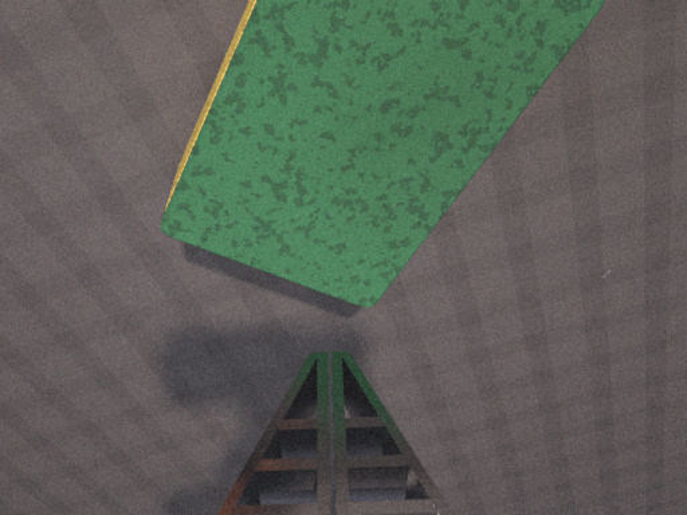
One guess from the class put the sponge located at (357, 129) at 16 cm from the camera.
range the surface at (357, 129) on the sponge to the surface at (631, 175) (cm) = 11.4
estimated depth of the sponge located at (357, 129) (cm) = 14.3
